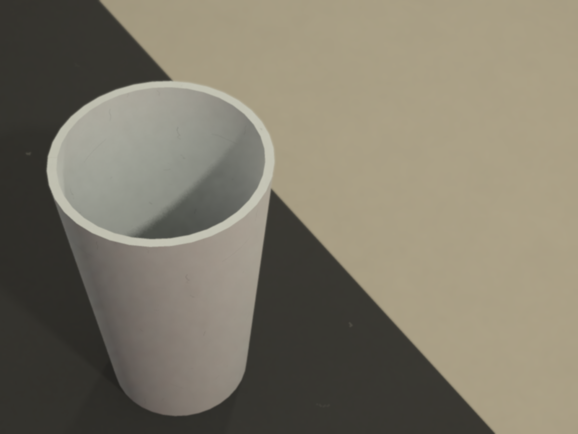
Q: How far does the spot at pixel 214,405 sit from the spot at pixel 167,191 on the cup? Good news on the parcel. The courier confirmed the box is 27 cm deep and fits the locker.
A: The 3D distance between the spot at pixel 167,191 on the cup and the spot at pixel 214,405 comes to 8.3 cm.
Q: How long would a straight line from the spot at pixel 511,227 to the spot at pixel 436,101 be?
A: A straight line from the spot at pixel 511,227 to the spot at pixel 436,101 would be 20.9 cm long.
